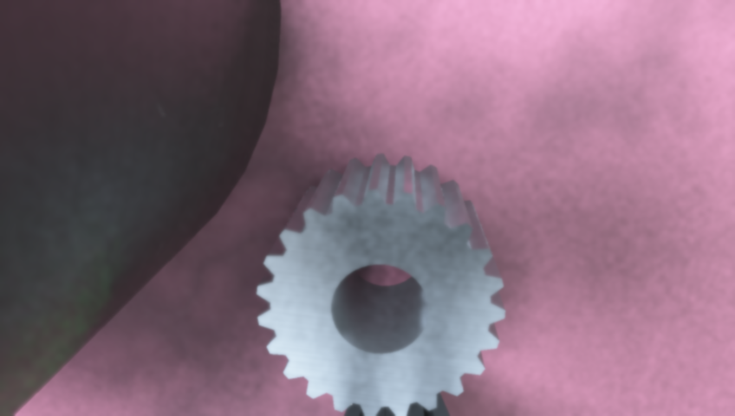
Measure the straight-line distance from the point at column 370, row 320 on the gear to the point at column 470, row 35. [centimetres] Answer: 4.1 cm
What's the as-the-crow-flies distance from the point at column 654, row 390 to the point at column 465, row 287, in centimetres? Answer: 4.7 cm
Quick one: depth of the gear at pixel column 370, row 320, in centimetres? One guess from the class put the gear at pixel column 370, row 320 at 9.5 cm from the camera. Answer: 8.7 cm
